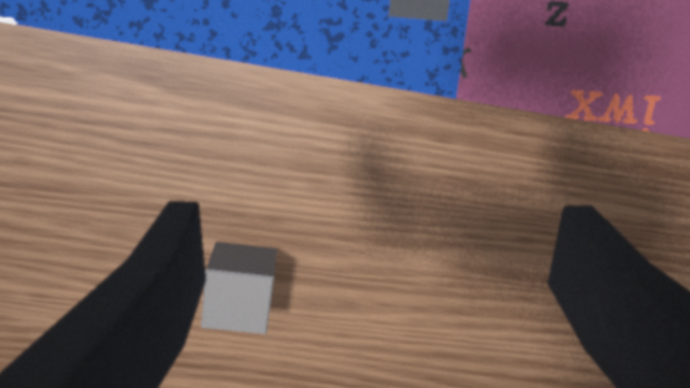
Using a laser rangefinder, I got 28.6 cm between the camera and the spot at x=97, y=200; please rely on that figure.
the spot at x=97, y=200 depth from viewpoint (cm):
28.6
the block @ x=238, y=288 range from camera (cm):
27.3
